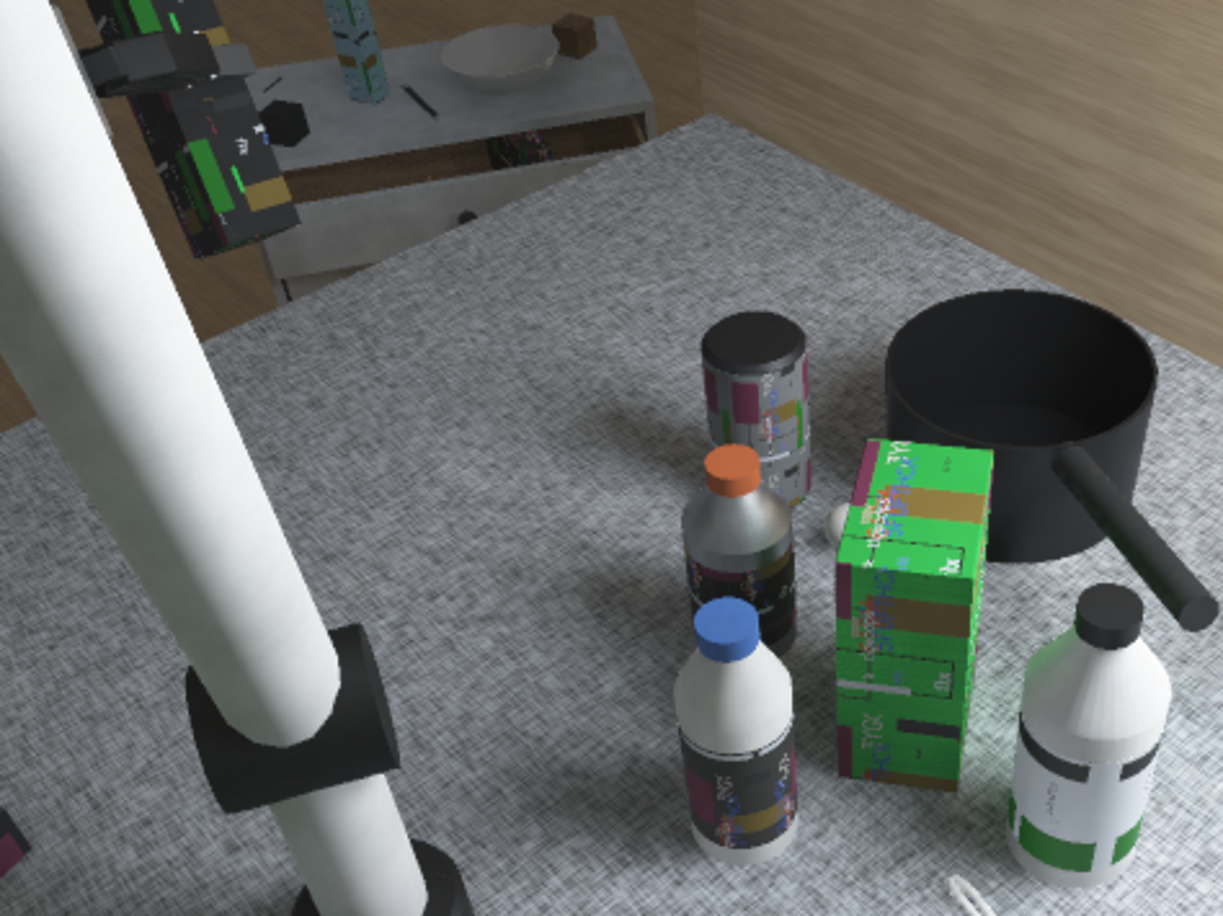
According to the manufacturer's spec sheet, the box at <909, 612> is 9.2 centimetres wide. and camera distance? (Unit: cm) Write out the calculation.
True size ≈ 9.2 cm (as stated)
Endpoints: (836, 609), (980, 621)
Size in the image = sqrt((980 - 836)^2 + (621 - 609)^2) = 144 px
Focal length ≈ 1450 px
Depth = focal length * true size / size in the image = 1450 * 9.2 / 144 = 92.6 cm
